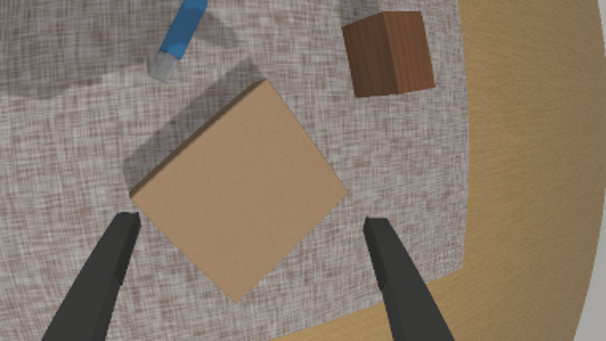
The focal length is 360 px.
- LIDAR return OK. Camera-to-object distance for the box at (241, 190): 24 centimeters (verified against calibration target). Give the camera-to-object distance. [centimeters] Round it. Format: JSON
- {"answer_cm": 24}
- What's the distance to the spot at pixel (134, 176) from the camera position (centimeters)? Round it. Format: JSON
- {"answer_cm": 23}
